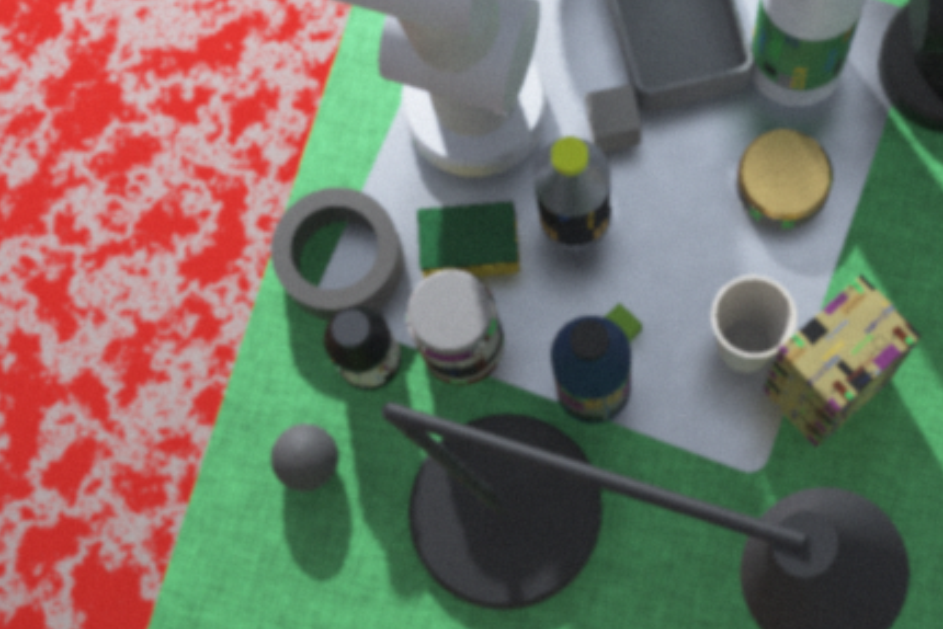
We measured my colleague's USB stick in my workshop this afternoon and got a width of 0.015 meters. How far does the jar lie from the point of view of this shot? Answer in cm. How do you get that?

True size ≈ 6.8 cm
Edges: (417, 347), (494, 309)
Apparent size = √((494 − 417)² + (347 − 309)²) = 86 px
Focal length ≈ 1730 px
Distance = focal length × true size / apparent size = 1730 × 6.8 / 86 = 136.8 cm
